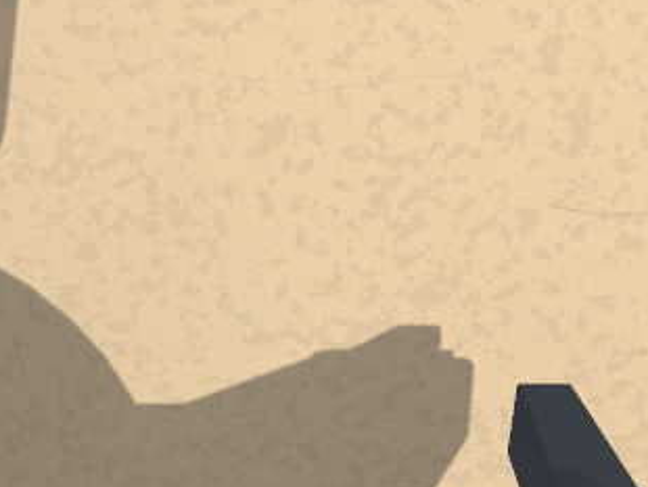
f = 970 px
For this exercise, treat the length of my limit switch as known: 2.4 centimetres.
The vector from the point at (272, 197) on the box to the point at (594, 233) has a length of 4 centimetres.
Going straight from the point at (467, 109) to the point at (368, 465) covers 6 centimetres.
